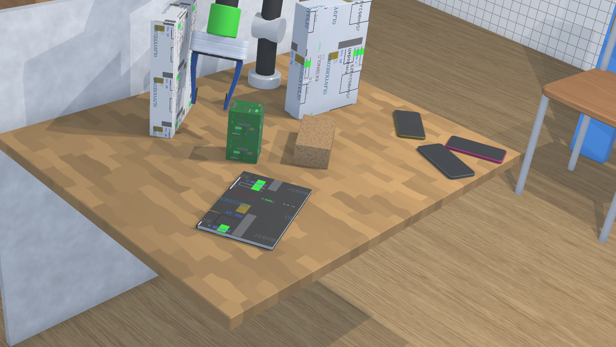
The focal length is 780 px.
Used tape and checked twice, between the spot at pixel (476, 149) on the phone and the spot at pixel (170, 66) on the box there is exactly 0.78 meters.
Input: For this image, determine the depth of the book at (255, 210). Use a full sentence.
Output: Measured from the camera, the book at (255, 210) is 1.6 meters away.
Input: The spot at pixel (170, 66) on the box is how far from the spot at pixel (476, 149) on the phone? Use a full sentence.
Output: The vector from the spot at pixel (476, 149) on the phone to the spot at pixel (170, 66) on the box has a length of 0.78 meters.
